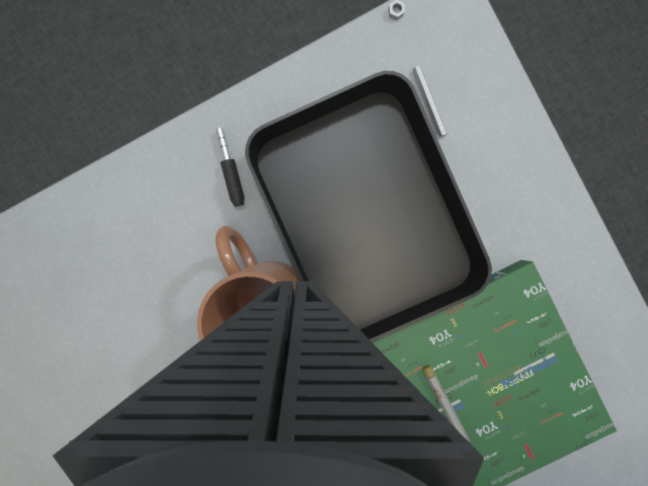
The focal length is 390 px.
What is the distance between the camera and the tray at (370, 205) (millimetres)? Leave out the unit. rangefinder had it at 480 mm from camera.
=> 480
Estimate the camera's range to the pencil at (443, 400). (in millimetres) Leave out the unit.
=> 449
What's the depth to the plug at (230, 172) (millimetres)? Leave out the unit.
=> 467
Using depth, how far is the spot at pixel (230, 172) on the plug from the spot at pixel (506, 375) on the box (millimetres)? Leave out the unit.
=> 405
